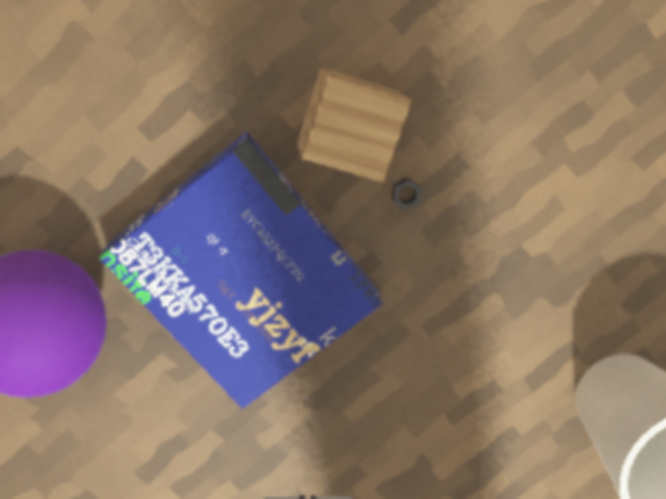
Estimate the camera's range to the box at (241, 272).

approximately 371 millimeters

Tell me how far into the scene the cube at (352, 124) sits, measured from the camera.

approximately 340 millimeters

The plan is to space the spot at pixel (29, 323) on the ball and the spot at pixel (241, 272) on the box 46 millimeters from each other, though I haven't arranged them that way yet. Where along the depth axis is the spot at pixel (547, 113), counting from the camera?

approximately 386 millimeters

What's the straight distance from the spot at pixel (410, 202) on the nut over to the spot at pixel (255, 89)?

approximately 91 millimeters

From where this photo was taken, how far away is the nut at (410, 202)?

approximately 387 millimeters

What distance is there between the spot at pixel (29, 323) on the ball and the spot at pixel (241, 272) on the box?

approximately 97 millimeters

